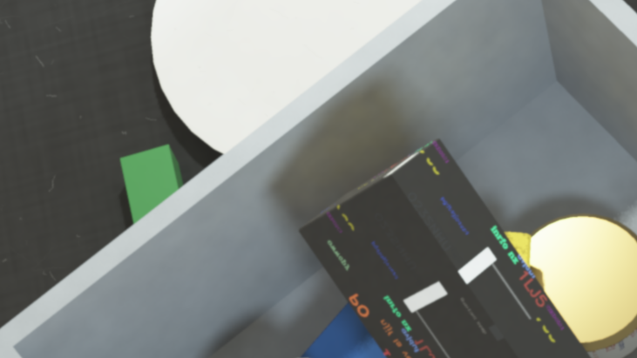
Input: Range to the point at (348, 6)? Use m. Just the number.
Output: 1.53
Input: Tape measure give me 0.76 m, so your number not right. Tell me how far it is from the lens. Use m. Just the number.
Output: 0.76
